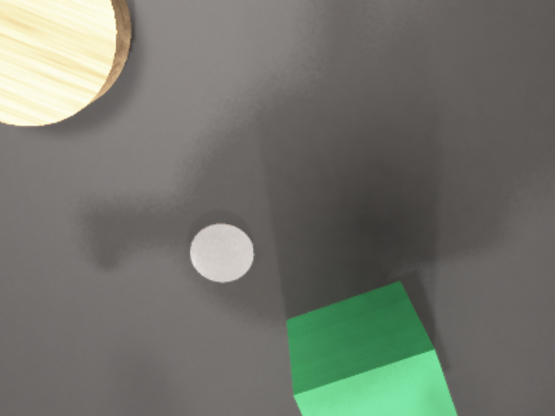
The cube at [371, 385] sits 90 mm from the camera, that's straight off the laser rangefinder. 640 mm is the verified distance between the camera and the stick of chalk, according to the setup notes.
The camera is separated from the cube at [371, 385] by 90 mm.
